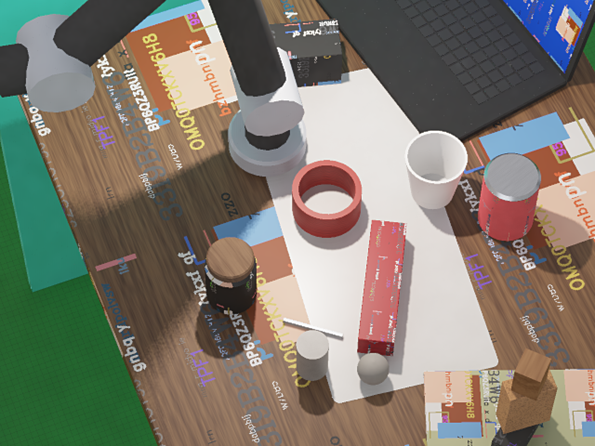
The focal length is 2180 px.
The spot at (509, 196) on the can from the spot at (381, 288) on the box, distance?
approx. 0.2 m
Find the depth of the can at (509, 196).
approx. 2.8 m
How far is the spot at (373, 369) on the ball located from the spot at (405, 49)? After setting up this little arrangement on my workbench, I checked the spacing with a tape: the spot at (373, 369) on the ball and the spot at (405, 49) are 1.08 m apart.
1.08 m
